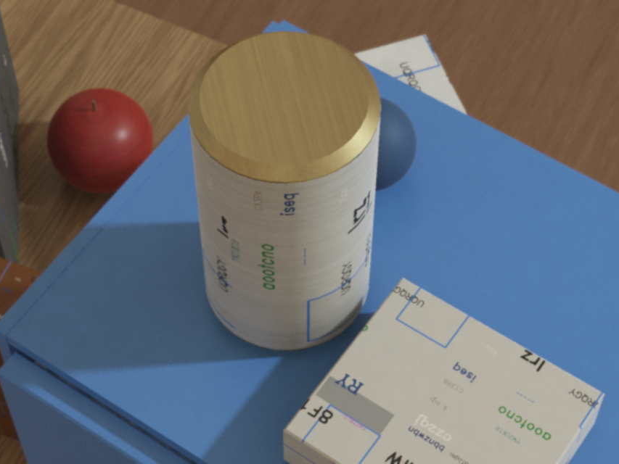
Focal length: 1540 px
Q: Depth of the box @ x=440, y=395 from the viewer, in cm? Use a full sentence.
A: The camera depth at the box @ x=440, y=395 is 56.9 centimetres.
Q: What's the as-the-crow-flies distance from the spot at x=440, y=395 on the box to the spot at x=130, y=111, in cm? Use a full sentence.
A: In the real scene, the spot at x=440, y=395 on the box and the spot at x=130, y=111 are separated by 59.4 centimetres, point to point.
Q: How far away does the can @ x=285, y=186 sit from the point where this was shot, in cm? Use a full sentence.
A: The distance between the lens and the can @ x=285, y=186 is 51.2 centimetres.
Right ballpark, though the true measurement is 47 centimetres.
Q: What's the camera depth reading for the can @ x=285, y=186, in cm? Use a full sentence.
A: The z-distance from the camera to the can @ x=285, y=186 is 47 centimetres.
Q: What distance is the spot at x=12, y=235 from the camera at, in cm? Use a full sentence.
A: The spot at x=12, y=235 has a depth from the camera of 101.2 centimetres.
